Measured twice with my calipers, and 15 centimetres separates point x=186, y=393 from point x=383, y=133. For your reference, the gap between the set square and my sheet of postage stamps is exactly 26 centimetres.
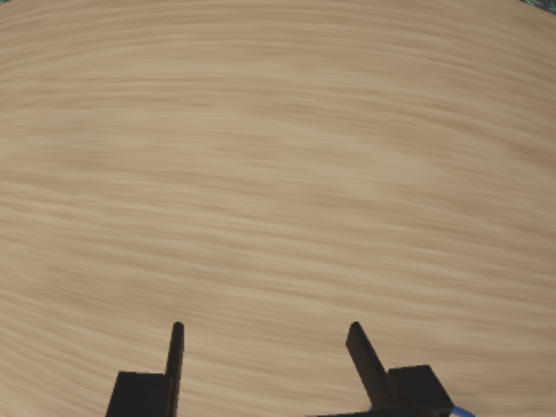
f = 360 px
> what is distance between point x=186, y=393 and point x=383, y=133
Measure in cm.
15 centimetres.
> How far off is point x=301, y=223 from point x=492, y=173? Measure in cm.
9.6 centimetres.
